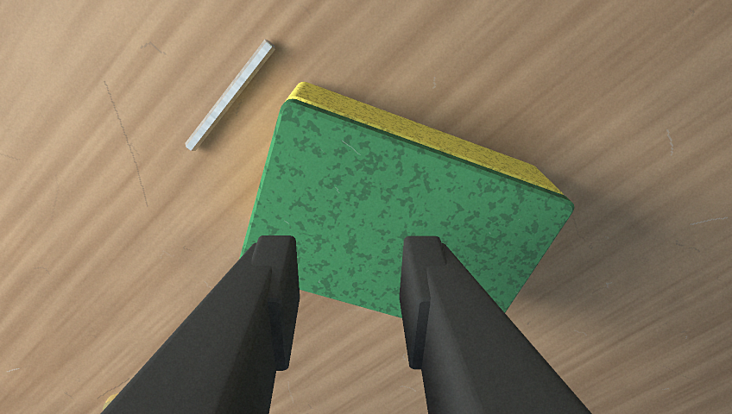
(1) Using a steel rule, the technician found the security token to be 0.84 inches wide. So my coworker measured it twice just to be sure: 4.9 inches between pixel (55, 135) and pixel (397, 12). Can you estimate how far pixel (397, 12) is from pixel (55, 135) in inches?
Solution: 4.9
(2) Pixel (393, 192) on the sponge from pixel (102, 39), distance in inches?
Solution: 4.1
